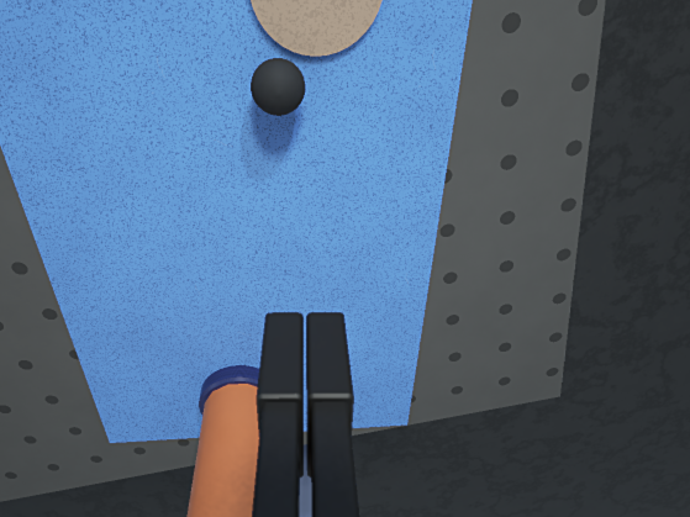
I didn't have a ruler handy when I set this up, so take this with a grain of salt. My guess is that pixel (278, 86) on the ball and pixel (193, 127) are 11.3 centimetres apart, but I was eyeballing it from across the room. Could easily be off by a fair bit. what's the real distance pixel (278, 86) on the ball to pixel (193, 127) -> About 8.8 centimetres apart.
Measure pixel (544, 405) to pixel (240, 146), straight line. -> Looks like 172.5 centimetres.
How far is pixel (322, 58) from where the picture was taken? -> Around 35.4 centimetres.
